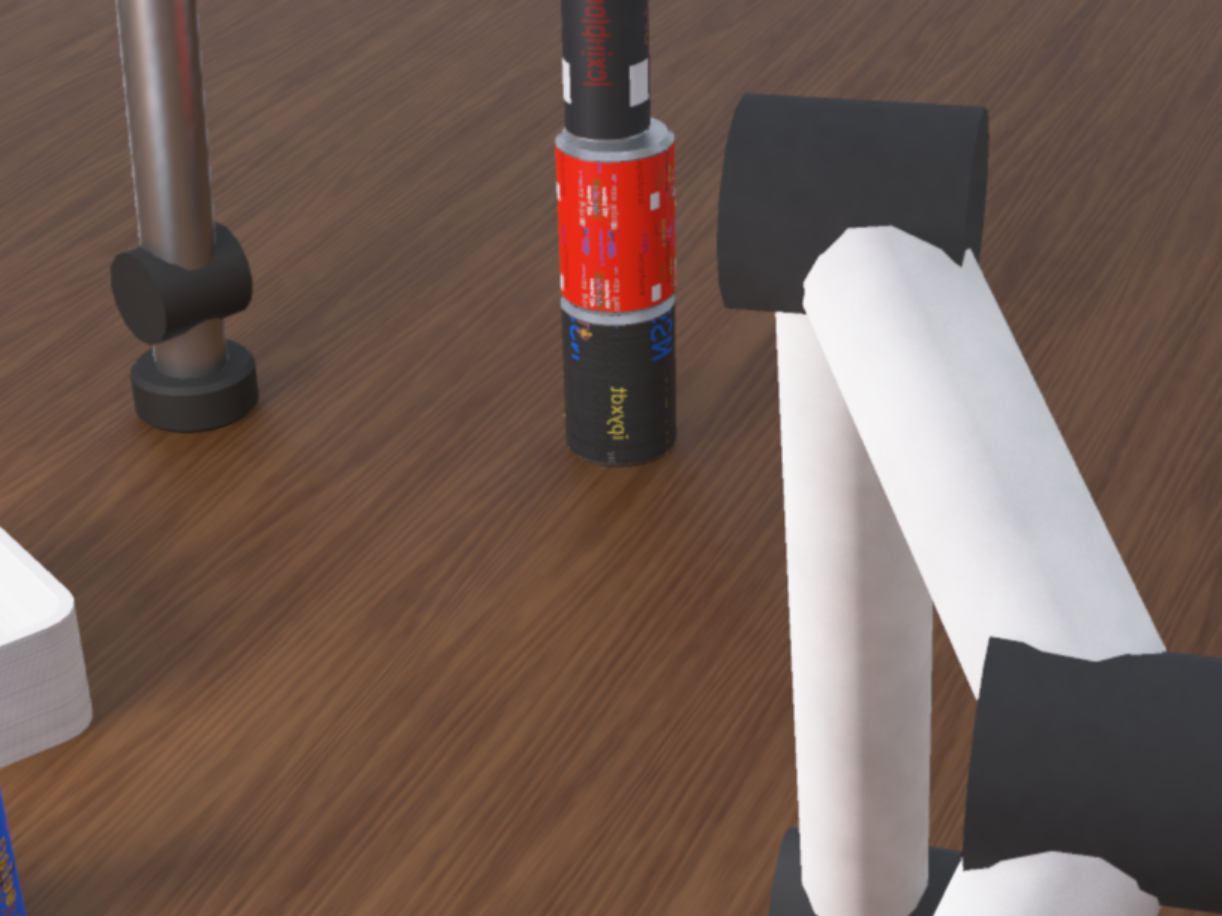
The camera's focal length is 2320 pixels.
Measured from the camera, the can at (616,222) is 1.43 metres away.
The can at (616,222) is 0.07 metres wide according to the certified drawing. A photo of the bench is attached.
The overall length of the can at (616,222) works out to 0.11 metres.
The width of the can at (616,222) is 0.07 metres.
